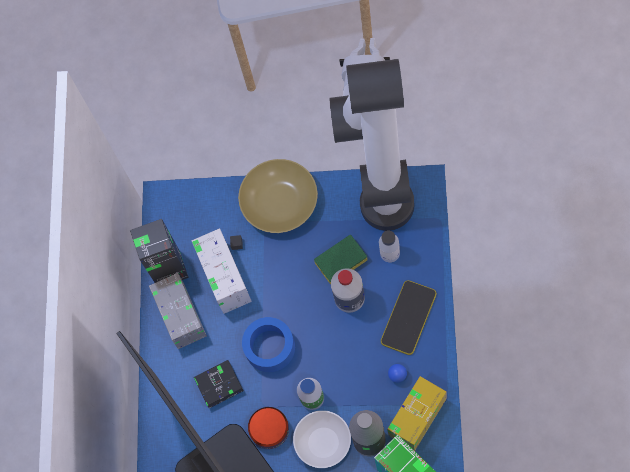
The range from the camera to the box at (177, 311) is 2.85 m.
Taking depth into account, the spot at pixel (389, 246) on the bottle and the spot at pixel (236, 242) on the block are 0.35 m apart.
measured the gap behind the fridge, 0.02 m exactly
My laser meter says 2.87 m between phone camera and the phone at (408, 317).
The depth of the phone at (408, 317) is 2.87 m.
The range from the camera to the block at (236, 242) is 2.95 m.
